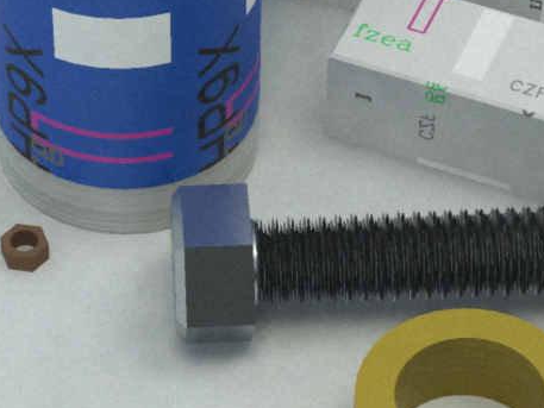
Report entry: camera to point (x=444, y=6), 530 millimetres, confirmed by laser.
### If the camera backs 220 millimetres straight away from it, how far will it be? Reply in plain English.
That would be 750 millimetres.

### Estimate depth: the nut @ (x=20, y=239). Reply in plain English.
517 millimetres.

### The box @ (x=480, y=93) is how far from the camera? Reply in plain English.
It's 515 millimetres away.

